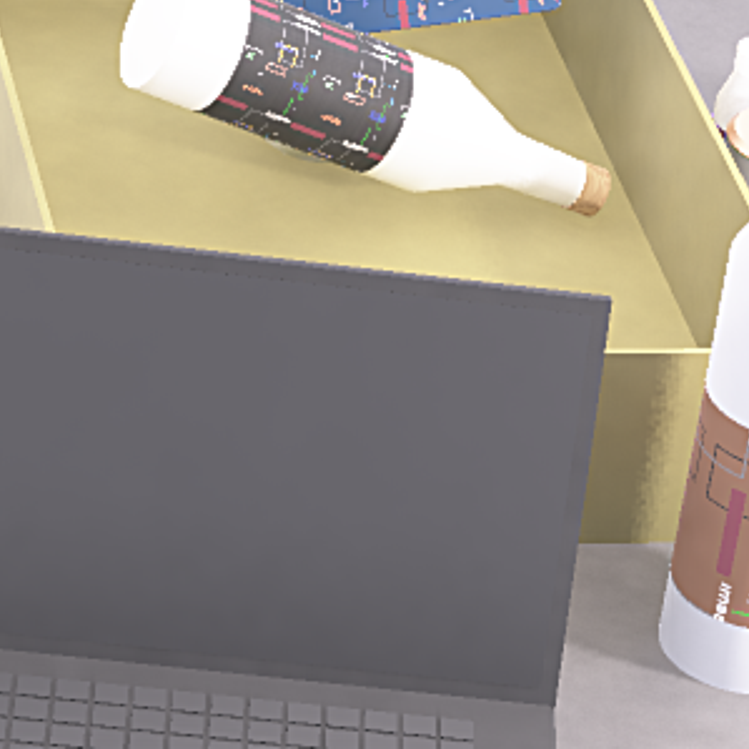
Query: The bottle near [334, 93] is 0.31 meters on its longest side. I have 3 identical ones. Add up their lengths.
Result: 0.93 meters
